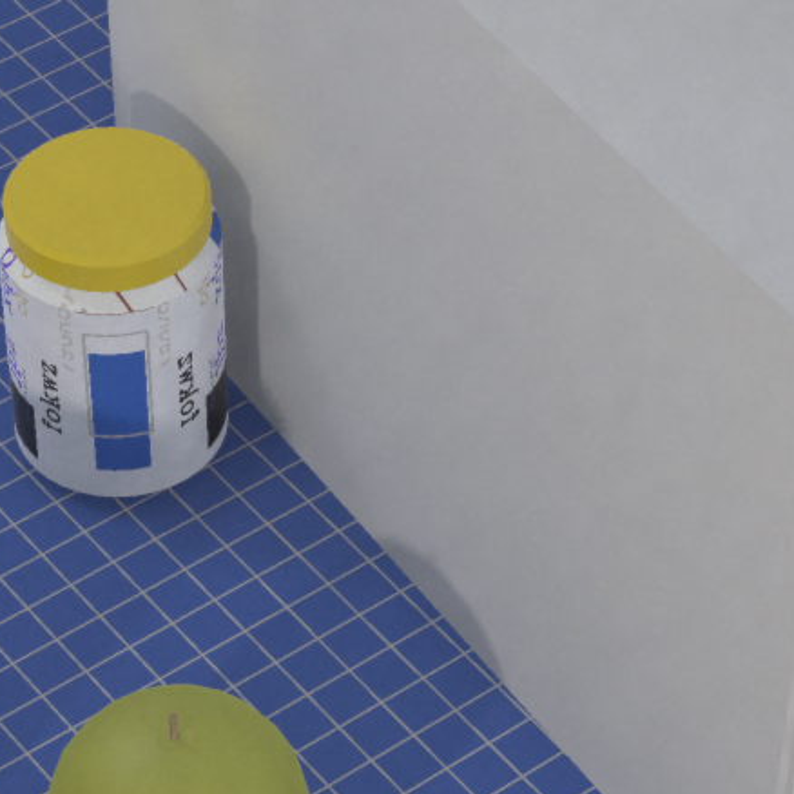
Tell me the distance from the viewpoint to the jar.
118.1 cm.
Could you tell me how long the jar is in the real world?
12.7 cm.
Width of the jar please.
7.3 cm.
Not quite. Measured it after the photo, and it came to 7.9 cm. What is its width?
7.9 cm.
